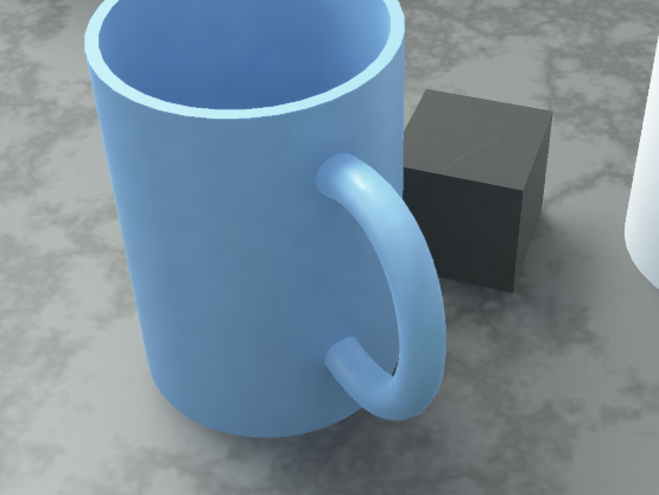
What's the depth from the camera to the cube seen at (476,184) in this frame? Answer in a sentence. The camera sees the cube seen at (476,184) at a depth of 12.3 inches.
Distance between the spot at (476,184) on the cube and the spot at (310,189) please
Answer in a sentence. The vector from the spot at (476,184) on the cube to the spot at (310,189) has a length of 3.1 inches.
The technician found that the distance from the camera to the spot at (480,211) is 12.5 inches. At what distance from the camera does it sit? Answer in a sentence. The depth at the spot at (480,211) is 12.5 inches.
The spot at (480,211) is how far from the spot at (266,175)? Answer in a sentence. The distance from the spot at (266,175) to the spot at (480,211) is 3.7 inches.
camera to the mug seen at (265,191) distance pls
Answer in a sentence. The camera sees the mug seen at (265,191) at a depth of 9.6 inches.
